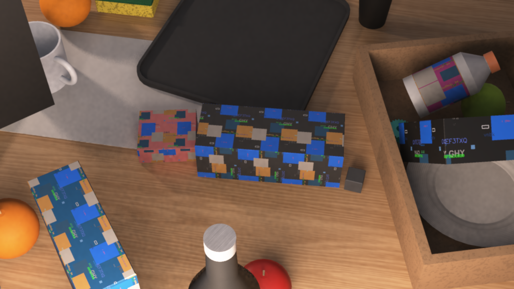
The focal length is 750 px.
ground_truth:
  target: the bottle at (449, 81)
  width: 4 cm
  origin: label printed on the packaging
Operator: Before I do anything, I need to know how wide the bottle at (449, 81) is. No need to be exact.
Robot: 4 cm
